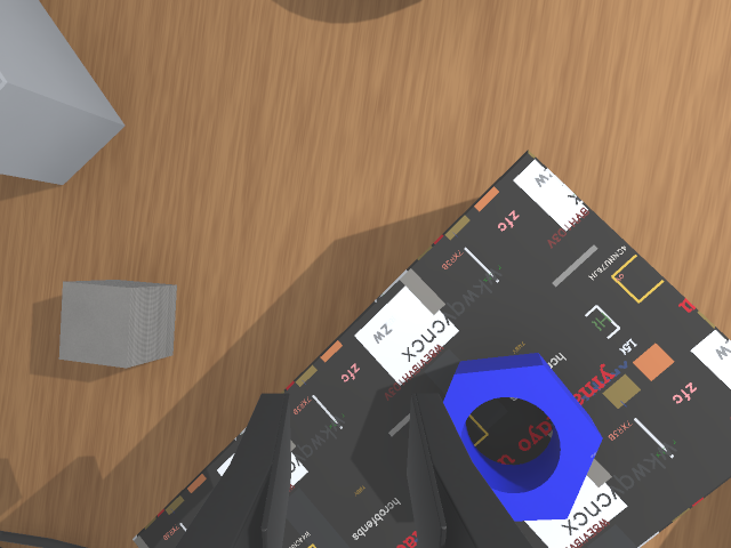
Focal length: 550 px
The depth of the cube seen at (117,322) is 24 cm.
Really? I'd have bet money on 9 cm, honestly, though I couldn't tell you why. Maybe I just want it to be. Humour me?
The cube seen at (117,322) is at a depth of 24 cm.
